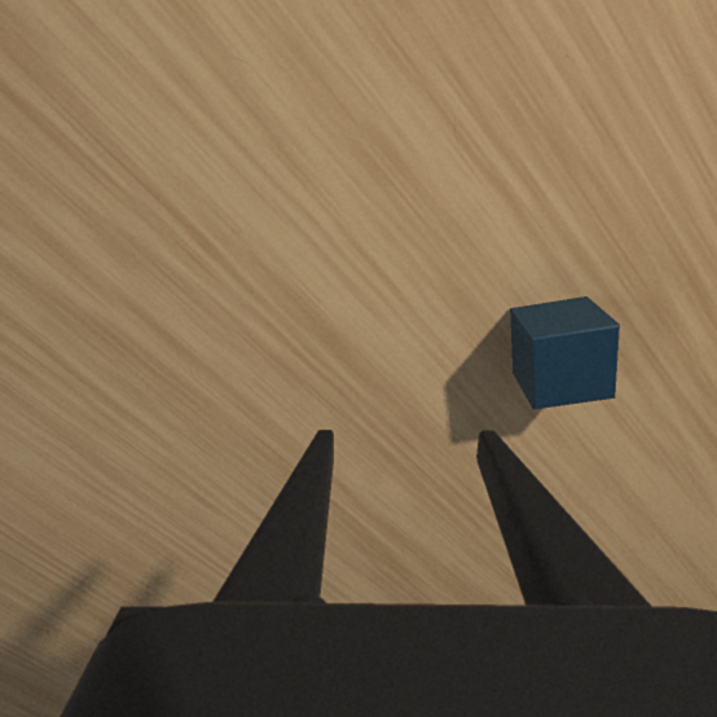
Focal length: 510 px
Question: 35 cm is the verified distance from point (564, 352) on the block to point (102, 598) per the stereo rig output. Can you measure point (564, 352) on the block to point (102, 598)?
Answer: Straight line: 35 cm.

